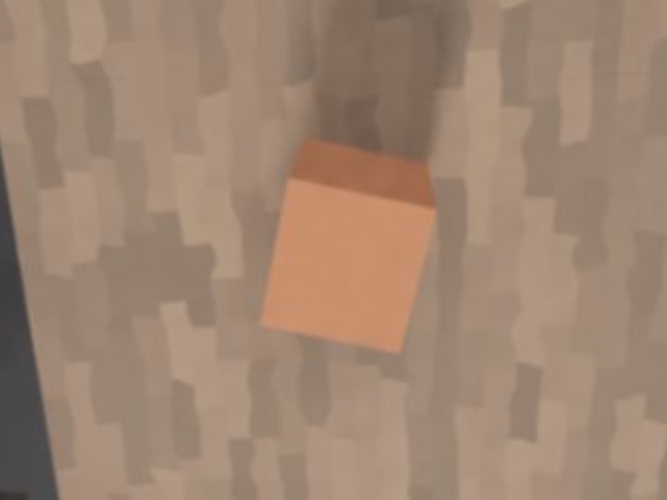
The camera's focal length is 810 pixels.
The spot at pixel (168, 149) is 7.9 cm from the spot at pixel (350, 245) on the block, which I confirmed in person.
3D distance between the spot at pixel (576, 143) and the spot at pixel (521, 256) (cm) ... 4.2
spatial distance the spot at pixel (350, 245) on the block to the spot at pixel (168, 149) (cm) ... 7.9
